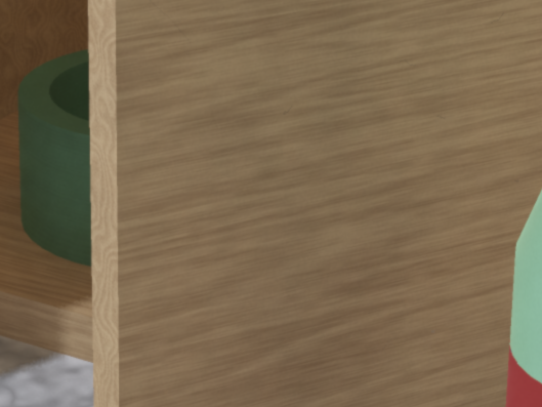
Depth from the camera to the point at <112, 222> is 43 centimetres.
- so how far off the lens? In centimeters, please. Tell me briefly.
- 43 centimetres, going by the figure you gave.
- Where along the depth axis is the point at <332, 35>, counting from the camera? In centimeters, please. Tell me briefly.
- 43.8 centimetres.
